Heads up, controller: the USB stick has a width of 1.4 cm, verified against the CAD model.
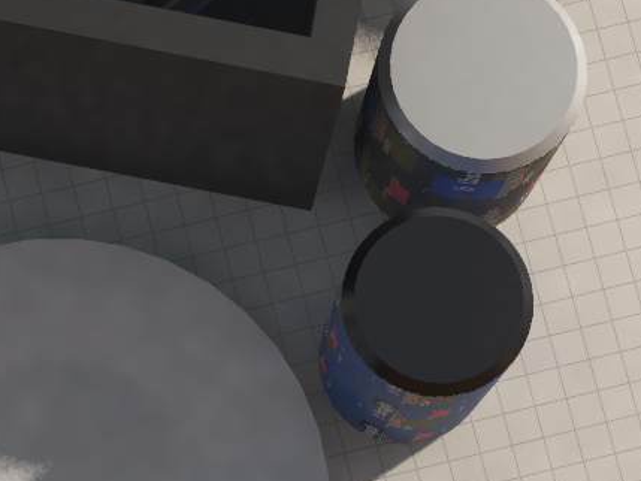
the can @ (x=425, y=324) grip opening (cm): 6.3
